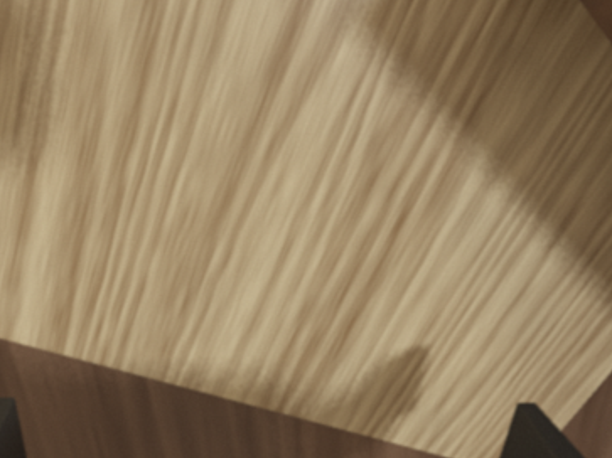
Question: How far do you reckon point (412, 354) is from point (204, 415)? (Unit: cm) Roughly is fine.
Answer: About 6cm, straight-line.

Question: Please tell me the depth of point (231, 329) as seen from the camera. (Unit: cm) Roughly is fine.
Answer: 14cm.

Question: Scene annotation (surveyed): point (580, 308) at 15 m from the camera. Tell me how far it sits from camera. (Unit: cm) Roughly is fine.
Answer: That 15 m doesn't fit this picture. I'd estimate 15cm.

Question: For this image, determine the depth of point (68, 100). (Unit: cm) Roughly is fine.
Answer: That's 11cm.

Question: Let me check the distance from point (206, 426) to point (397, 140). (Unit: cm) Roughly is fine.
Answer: The distance is about 9cm.

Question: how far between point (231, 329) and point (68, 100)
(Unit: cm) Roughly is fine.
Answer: It's about 6cm.

